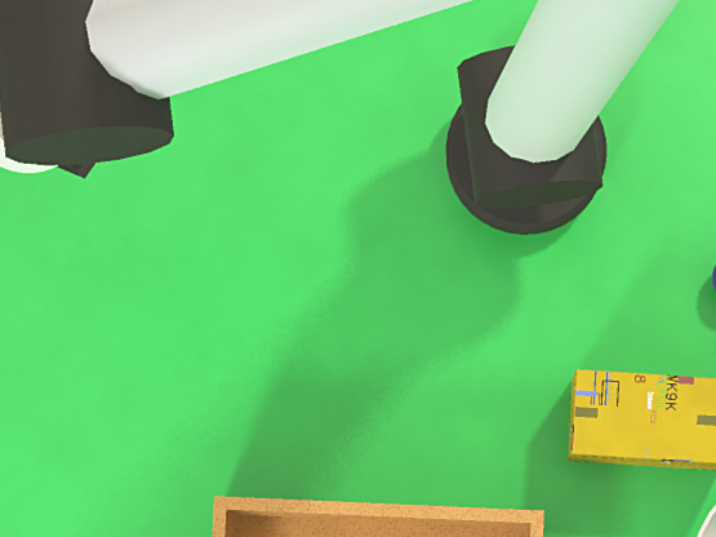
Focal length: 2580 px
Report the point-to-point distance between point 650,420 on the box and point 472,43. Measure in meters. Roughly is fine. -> ~0.4 metres
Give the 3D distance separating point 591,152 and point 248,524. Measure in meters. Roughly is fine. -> ~0.4 metres
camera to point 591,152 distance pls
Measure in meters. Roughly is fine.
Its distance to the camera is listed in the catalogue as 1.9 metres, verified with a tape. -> 1.9 metres
